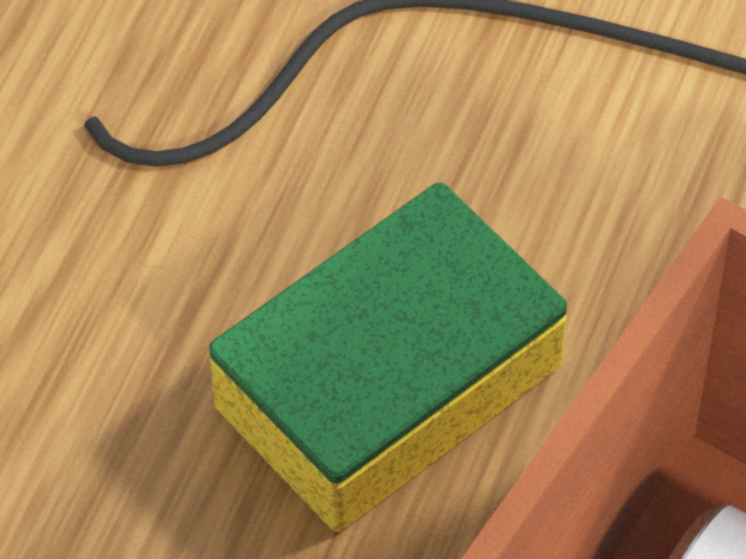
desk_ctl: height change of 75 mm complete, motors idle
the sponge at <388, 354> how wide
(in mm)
69
